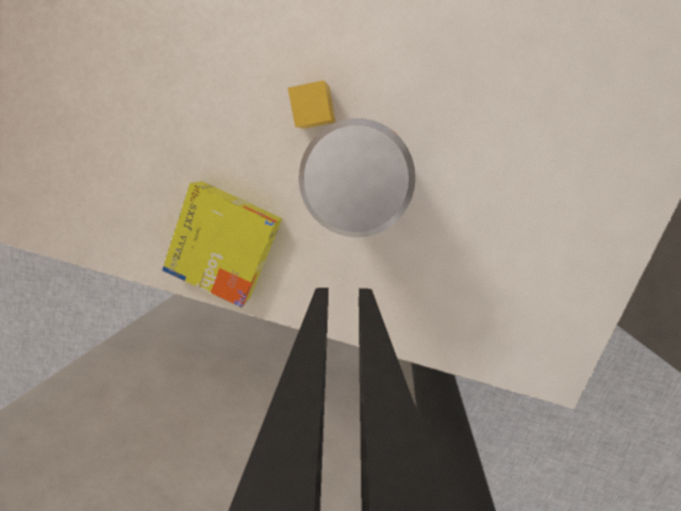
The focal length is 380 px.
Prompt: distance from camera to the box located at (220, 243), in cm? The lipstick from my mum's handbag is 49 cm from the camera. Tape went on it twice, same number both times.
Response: About 33.6 cm

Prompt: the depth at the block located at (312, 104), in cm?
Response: About 29.4 cm

